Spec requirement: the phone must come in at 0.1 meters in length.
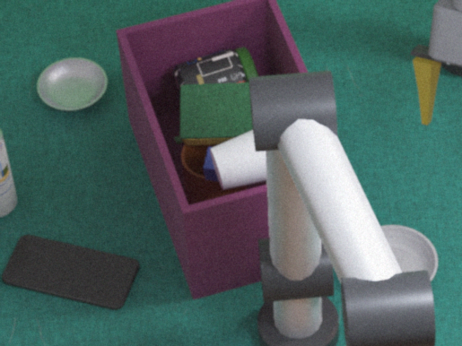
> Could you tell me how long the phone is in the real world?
Estimated 0.16 meters.
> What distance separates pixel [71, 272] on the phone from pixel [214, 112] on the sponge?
Somewhere around 0.26 meters.
